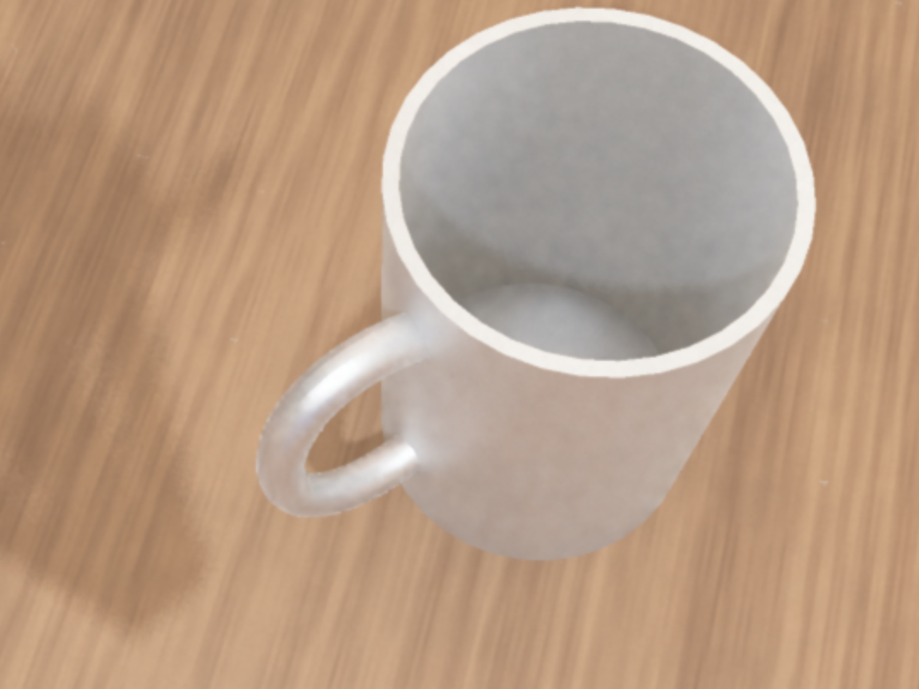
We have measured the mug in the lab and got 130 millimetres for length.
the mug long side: 130 millimetres
